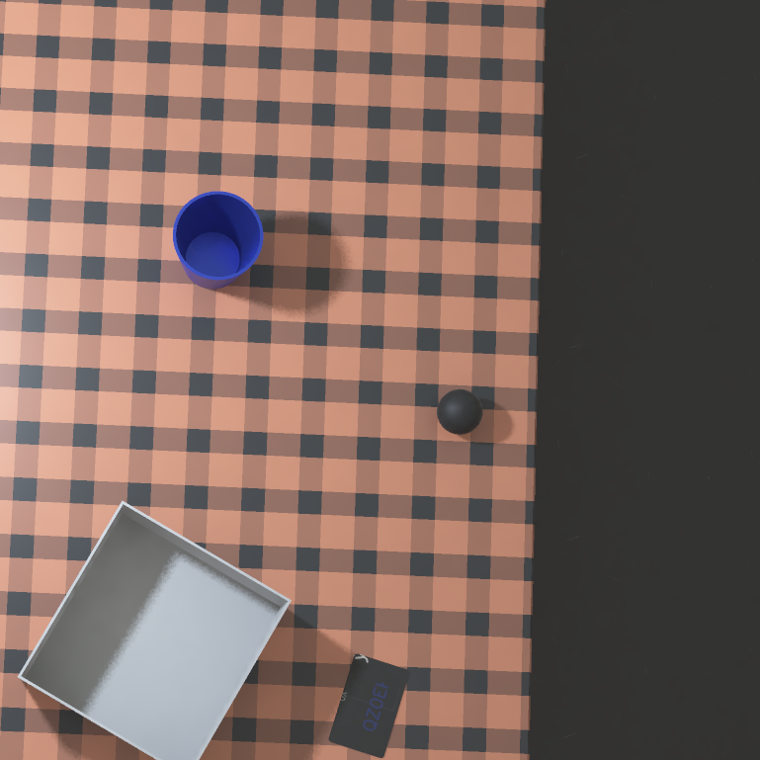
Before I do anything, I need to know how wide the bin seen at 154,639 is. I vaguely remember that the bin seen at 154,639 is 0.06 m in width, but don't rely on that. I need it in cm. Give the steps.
Distance ≈ 209.5 cm
Opposite edges: (69, 589), (239, 689)
Span in pixels = √((239 - 69)² + (689 - 589)²) = 197 px
Focal length ≈ 2250 px
True span = distance × span in pixels / focal length = 209.5 × 197 / 2250 = 18.3 cm
